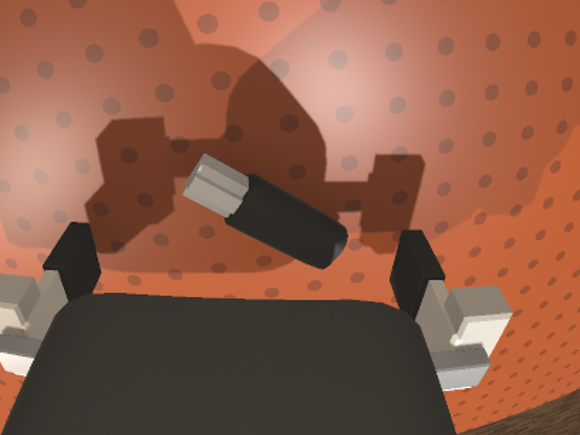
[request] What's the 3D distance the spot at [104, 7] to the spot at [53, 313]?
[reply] 83 millimetres
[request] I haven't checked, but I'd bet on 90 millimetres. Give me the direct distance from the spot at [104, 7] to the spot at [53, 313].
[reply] 83 millimetres
